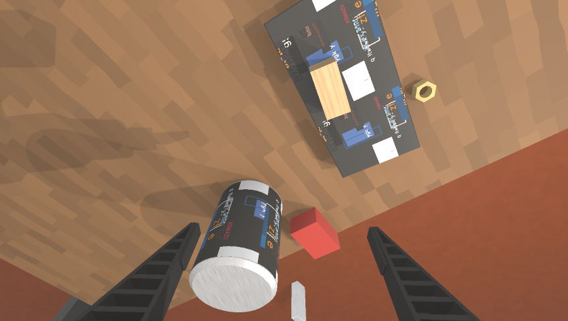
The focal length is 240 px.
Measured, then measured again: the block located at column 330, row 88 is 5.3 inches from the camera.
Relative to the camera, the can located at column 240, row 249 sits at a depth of 5.7 inches.
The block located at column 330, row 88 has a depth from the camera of 5.3 inches.
